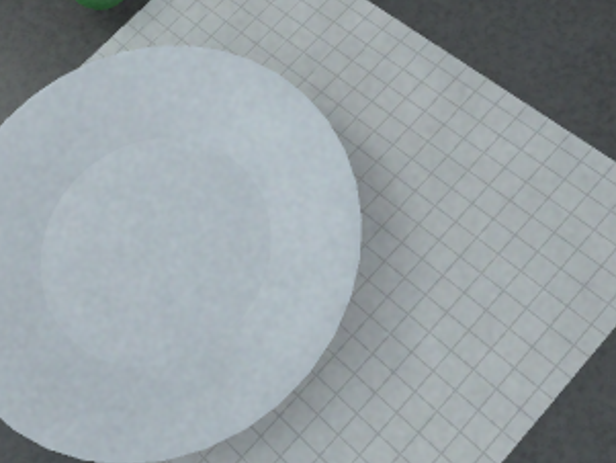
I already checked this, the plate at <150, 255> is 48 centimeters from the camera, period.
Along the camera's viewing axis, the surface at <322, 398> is 45 centimeters out.
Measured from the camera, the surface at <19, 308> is 47 centimeters away.
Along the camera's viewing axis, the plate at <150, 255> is 48 centimeters out.
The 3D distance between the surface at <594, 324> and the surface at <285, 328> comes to 15 centimeters.
